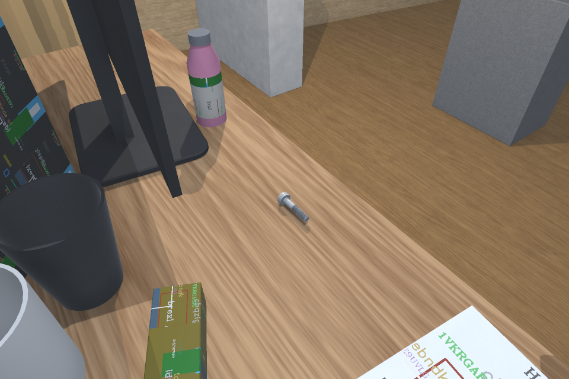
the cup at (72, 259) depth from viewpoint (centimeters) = 32.2
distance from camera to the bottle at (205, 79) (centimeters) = 55.8
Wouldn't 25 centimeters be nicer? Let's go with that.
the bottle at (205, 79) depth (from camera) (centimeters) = 55.8
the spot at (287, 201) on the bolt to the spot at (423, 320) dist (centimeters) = 19.5
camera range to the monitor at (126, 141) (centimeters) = 56.7
